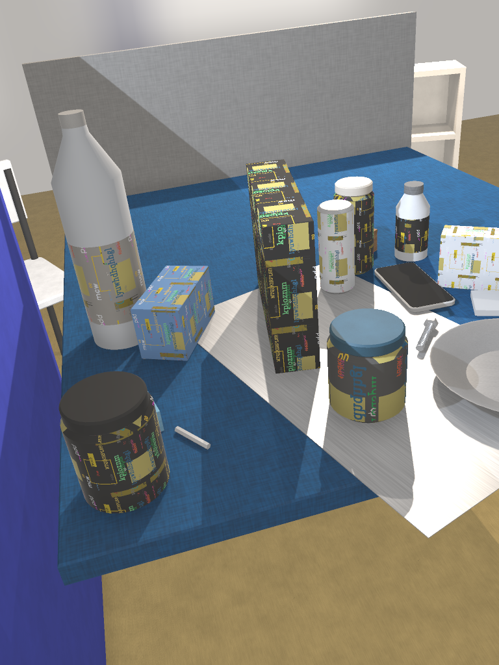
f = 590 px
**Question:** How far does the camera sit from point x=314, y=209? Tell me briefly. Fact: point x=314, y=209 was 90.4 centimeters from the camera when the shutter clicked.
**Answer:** 90.4 centimeters, as you mentioned.

